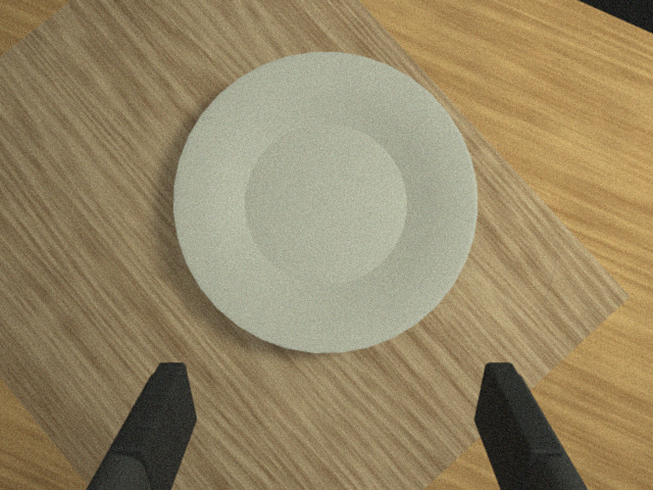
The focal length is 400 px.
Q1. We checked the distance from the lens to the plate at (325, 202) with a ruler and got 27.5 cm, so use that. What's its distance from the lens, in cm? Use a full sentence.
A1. The plate at (325, 202) has a depth from the camera of 27.5 cm.

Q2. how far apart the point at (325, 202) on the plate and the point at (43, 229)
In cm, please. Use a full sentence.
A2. The direct distance between the point at (325, 202) on the plate and the point at (43, 229) works out to 19.6 cm.

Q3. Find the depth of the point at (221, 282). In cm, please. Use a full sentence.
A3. Seen from the camera, the point at (221, 282) lies at a depth of 25.7 cm.

